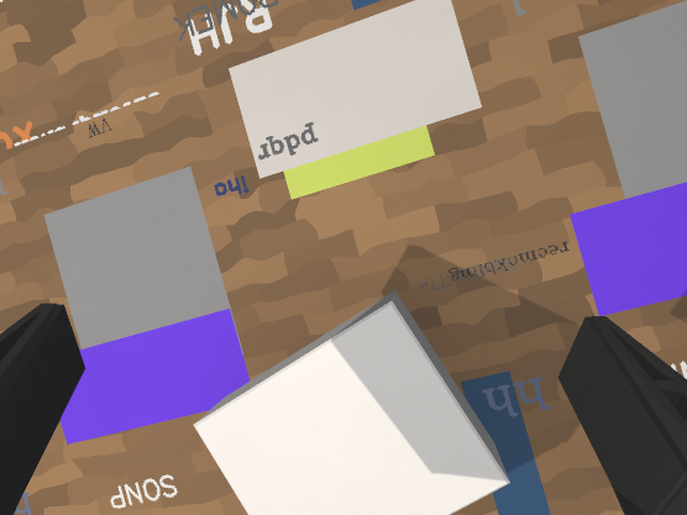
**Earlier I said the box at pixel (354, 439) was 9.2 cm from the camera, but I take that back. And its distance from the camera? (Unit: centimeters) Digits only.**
15.4

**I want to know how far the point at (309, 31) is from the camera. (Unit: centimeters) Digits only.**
18.1

